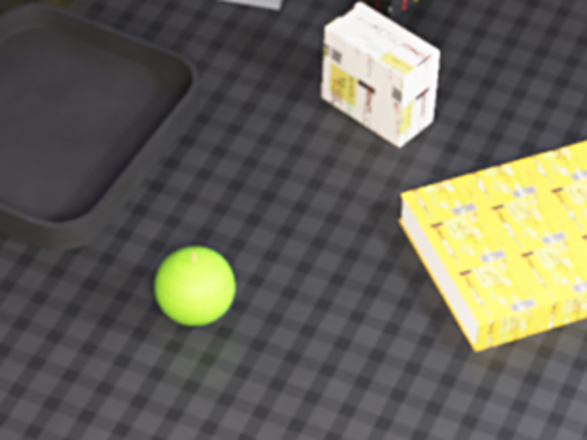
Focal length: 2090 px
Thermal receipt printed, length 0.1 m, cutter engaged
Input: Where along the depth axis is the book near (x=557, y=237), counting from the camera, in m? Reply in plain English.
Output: It's roughly 1.81 m from the lens.
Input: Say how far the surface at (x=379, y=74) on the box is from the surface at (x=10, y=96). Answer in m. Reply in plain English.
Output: 0.35 m
